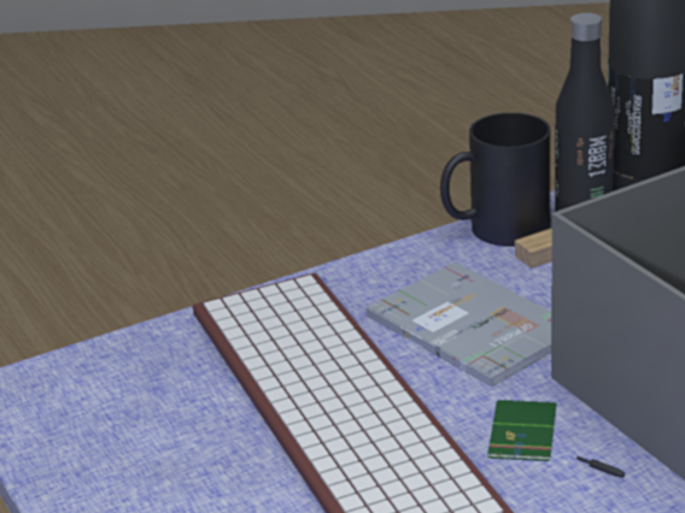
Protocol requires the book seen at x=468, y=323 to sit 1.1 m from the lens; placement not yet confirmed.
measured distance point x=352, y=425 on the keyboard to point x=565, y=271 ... 0.23 m
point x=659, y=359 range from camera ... 1.3 m
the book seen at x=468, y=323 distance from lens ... 1.53 m
